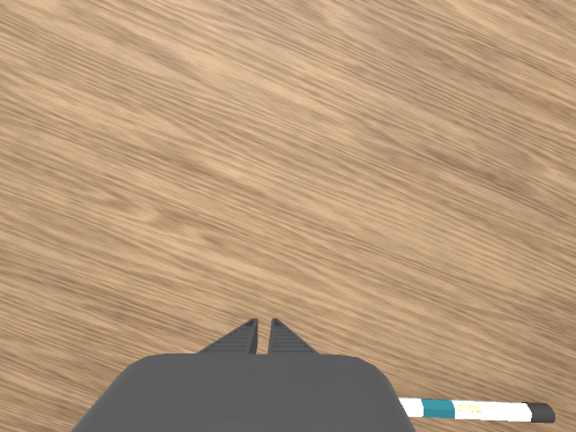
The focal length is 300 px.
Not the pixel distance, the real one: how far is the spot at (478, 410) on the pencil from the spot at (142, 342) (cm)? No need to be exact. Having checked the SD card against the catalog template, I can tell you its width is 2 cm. 20
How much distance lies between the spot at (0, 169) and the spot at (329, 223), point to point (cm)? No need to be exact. 18
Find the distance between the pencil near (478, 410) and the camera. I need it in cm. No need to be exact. 18
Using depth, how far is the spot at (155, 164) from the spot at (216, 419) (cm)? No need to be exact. 13
